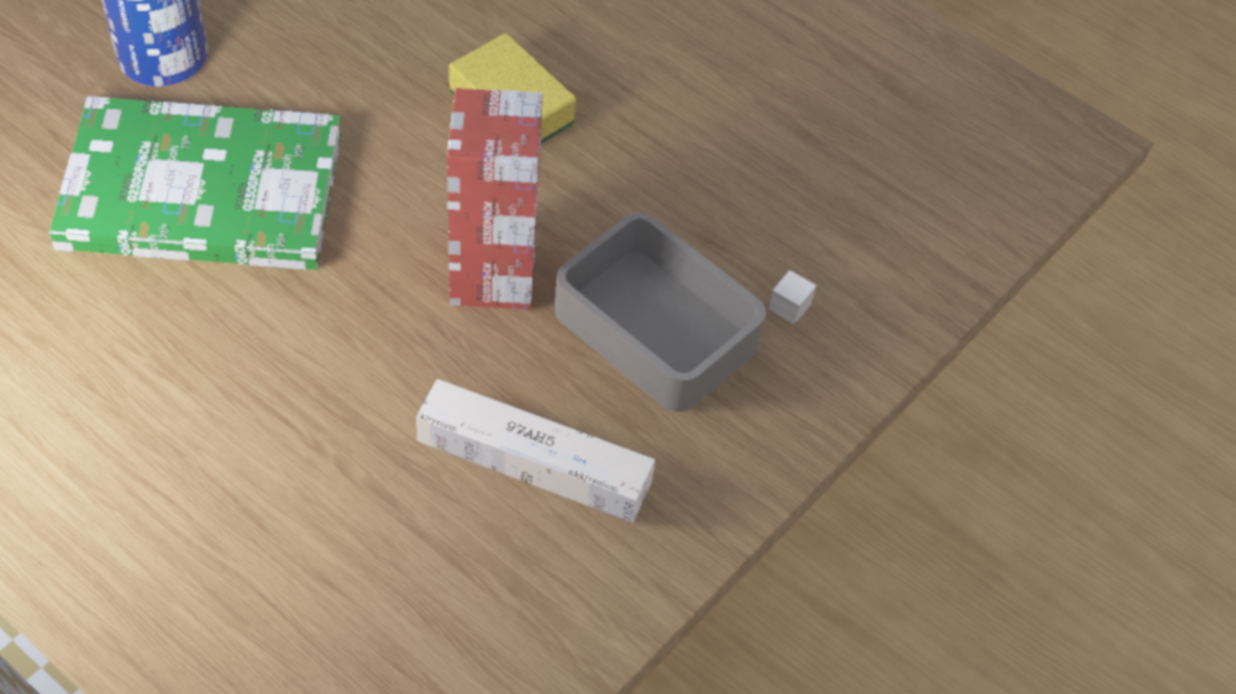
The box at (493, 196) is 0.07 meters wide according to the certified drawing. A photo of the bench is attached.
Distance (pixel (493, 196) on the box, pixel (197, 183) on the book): 0.31 meters
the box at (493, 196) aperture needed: 0.07 meters
